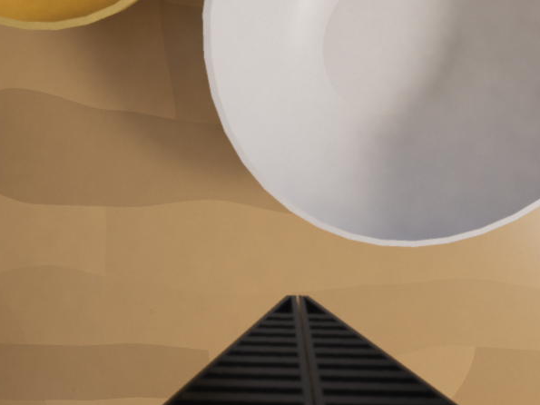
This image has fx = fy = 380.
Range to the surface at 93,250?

260 millimetres, roughly.

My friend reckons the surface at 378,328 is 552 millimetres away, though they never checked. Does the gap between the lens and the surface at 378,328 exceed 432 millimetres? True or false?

False.

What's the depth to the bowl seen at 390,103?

216 millimetres or so.

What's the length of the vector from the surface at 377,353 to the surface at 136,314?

roughly 224 millimetres

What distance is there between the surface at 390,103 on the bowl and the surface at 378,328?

Roughly 157 millimetres.

